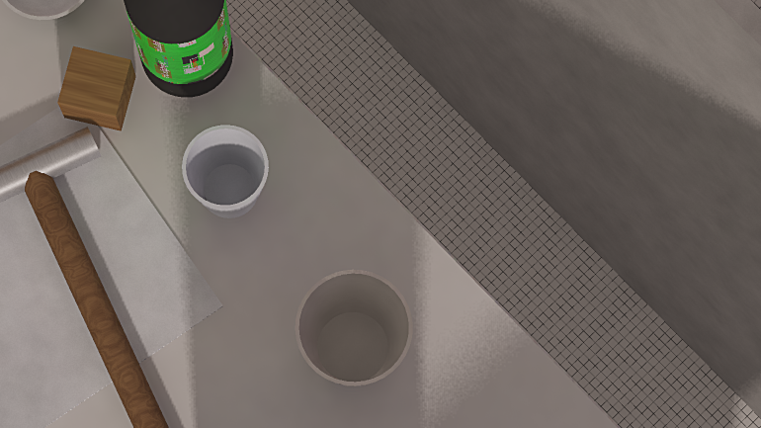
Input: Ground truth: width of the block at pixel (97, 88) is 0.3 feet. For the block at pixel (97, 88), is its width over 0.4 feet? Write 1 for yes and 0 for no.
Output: 0
